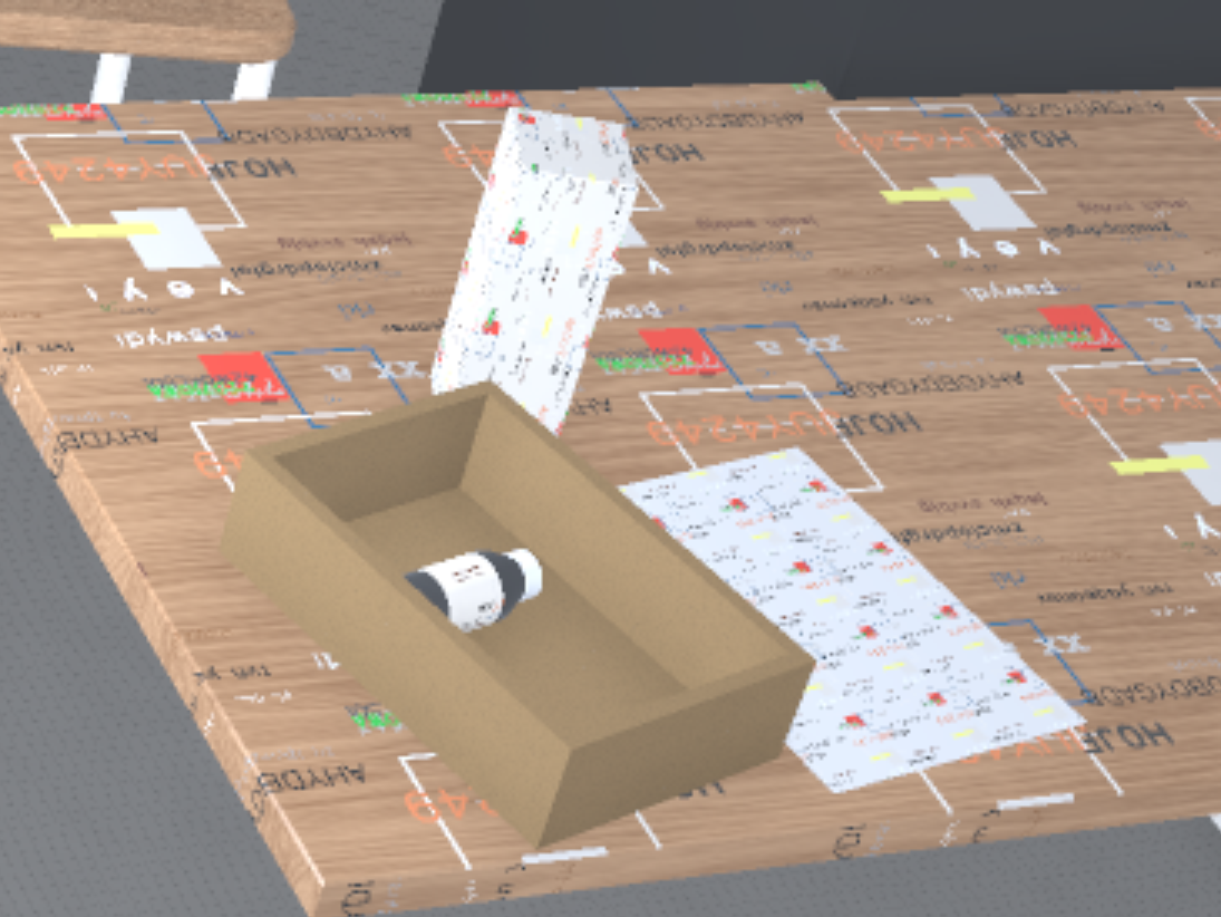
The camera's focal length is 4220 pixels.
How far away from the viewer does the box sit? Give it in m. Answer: 2.6 m.
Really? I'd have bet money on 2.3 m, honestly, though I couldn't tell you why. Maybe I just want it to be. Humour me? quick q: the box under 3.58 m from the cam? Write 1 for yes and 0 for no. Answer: 1
